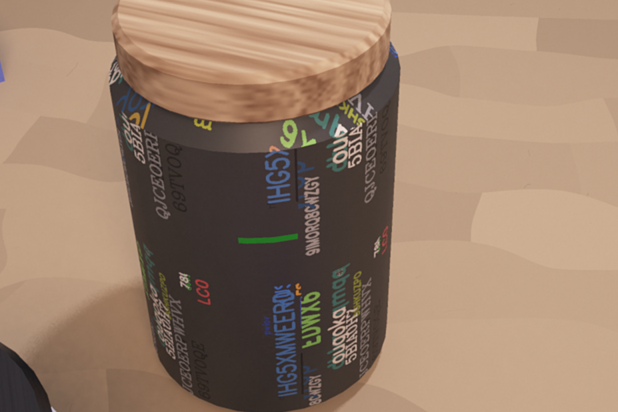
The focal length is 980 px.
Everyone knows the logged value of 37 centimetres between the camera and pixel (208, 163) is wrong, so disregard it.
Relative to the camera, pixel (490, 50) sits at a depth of 48.6 centimetres.
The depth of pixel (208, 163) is 24.6 centimetres.
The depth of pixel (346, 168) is 25.6 centimetres.
